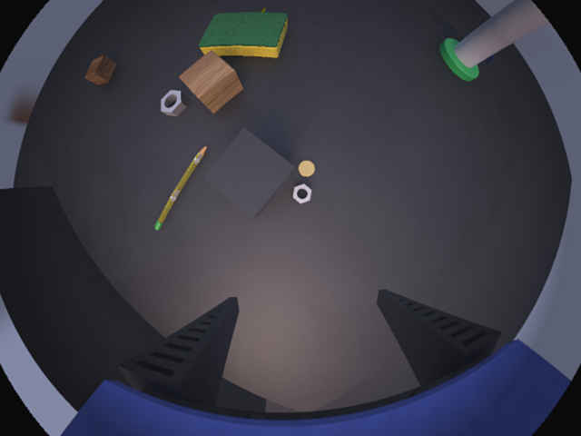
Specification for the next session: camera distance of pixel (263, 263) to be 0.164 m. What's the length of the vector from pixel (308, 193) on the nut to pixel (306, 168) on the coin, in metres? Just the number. 0.031
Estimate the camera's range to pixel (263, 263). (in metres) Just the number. 0.243
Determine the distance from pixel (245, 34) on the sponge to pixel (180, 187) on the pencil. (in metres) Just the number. 0.219
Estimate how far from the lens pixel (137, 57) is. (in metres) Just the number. 0.204
